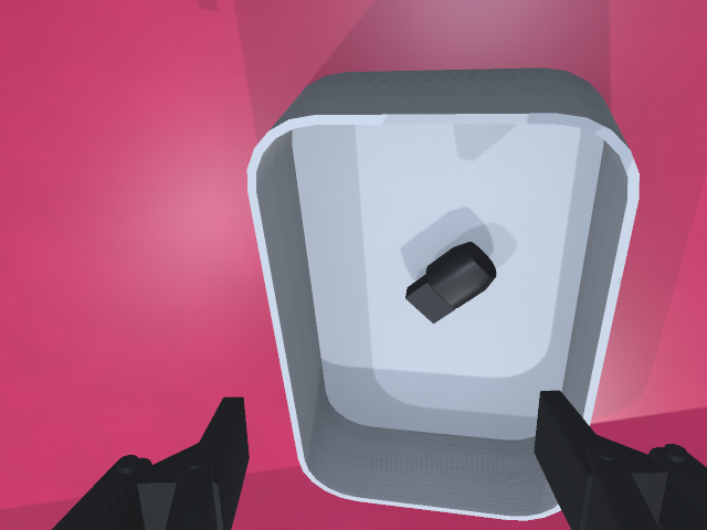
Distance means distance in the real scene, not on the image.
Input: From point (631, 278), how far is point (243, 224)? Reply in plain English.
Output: I get 0.149 m.
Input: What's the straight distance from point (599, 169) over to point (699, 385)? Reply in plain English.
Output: Just about 0.109 m.
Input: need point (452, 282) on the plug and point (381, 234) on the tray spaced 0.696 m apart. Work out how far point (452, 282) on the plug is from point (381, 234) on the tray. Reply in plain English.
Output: Approximately 0.033 m.
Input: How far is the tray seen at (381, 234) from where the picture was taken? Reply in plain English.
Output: That's 0.222 m.
